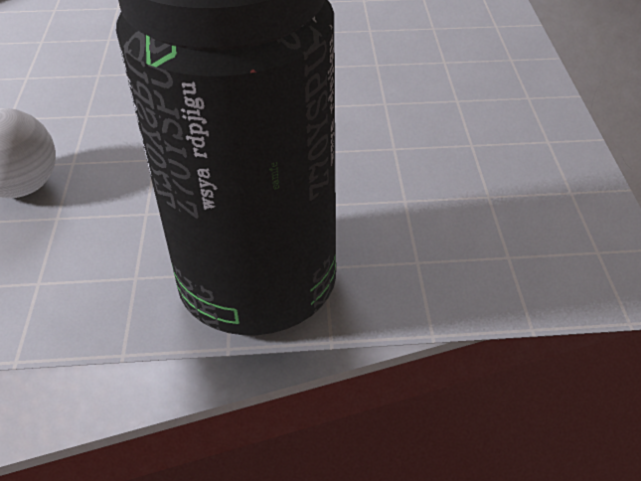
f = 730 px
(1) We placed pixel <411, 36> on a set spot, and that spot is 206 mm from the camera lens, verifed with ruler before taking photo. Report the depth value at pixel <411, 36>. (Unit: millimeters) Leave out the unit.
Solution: 206
